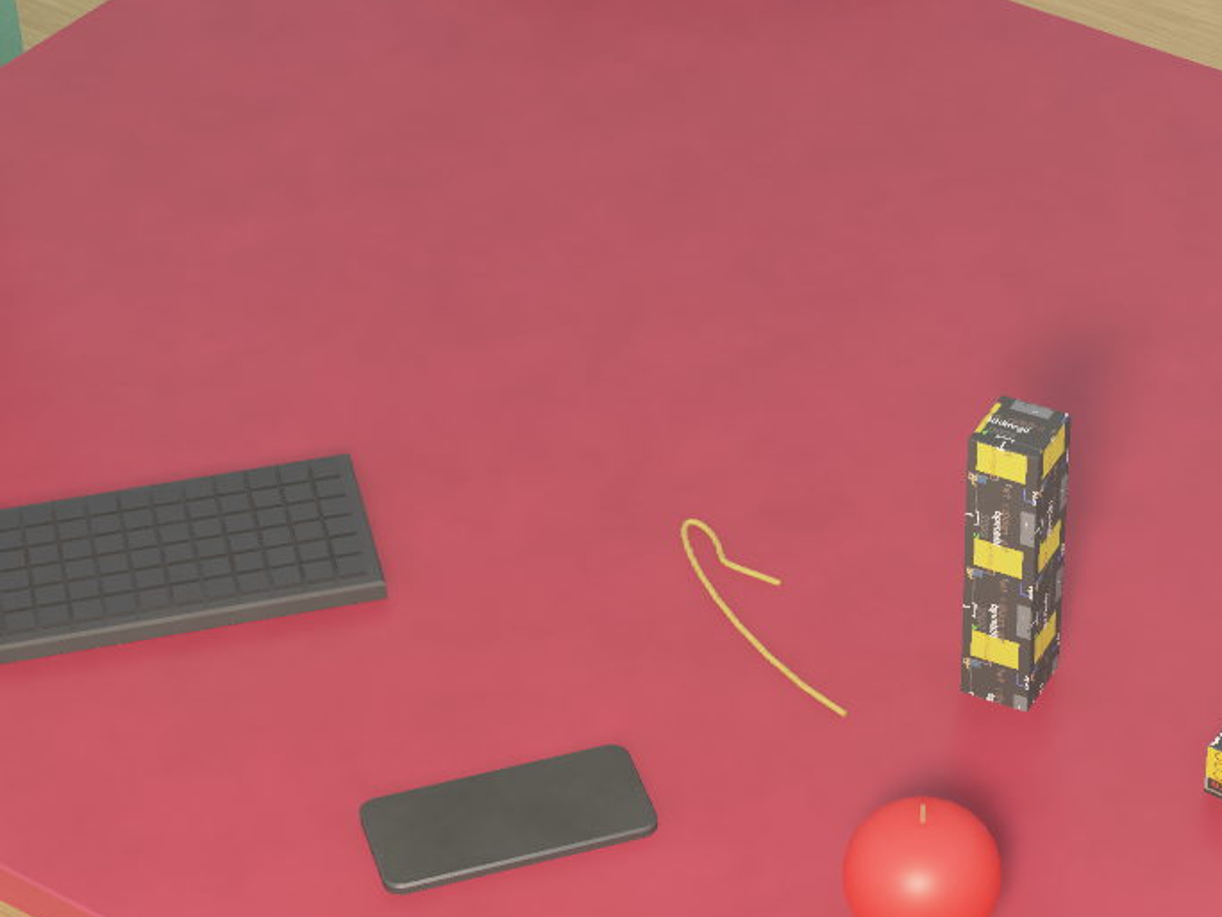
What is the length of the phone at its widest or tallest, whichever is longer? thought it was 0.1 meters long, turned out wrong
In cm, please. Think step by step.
Depth ≈ 196.6 cm
Opposite edges: (372, 850), (642, 786)
Size in the image = √((642 - 372)² + (850 - 786)²) = 277 px
Focal length ≈ 3630 px
Real size = depth × size in the image / focal length = 196.6 × 277 / 3630 = 15.0 cm
